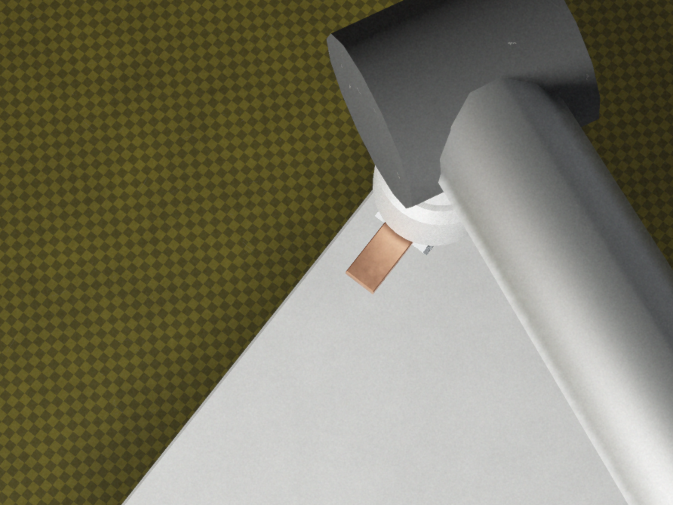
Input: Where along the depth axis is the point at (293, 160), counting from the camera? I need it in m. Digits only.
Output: 2.171
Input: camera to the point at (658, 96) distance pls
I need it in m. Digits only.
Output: 2.191
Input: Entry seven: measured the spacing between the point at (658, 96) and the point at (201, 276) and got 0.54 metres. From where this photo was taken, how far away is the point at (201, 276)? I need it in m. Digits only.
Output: 2.14
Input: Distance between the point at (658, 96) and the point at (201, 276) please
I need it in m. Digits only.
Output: 0.54
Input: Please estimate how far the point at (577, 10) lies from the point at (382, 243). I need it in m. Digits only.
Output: 1.351
